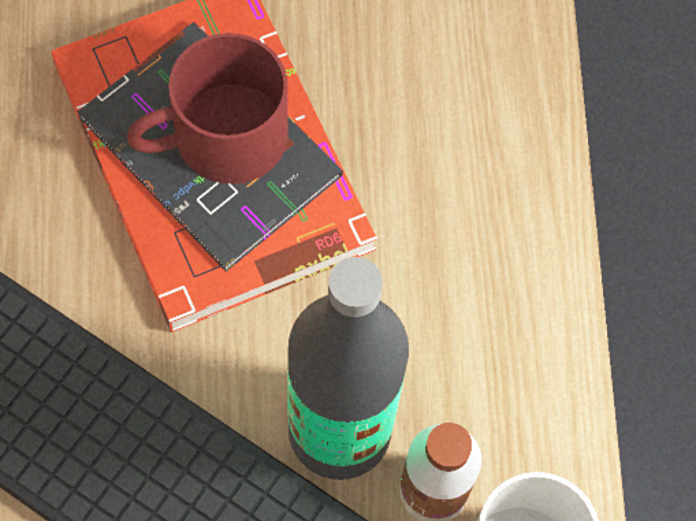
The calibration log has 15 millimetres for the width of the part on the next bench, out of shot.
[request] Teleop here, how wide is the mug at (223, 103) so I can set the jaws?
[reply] 93 millimetres, roughly.
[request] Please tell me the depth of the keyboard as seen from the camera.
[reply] Approximately 1155 millimetres.
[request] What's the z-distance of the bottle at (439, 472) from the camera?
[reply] The camera is 1059 millimetres from the bottle at (439, 472).
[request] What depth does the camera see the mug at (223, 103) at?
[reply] Maybe 1225 millimetres.
